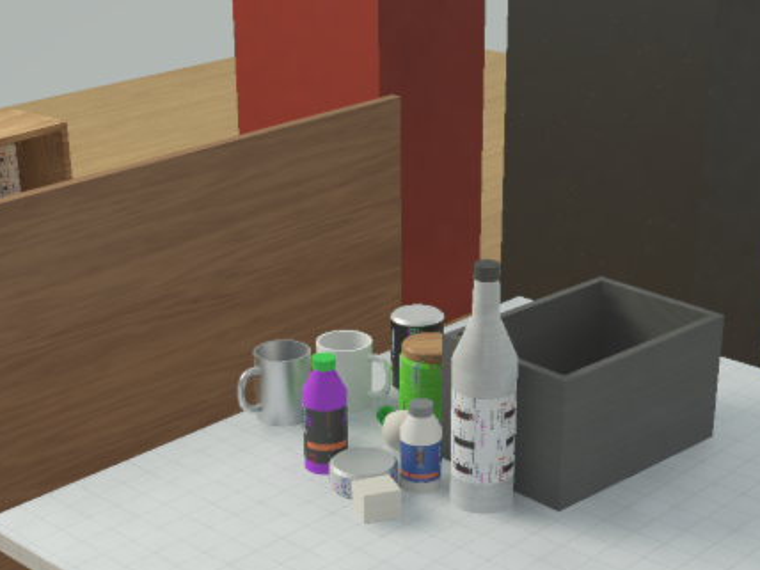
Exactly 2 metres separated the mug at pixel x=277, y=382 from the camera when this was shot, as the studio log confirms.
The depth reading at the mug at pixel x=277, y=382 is 2 metres.
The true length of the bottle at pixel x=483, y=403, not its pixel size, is 0.3 metres.
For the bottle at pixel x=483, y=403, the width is 0.07 metres.
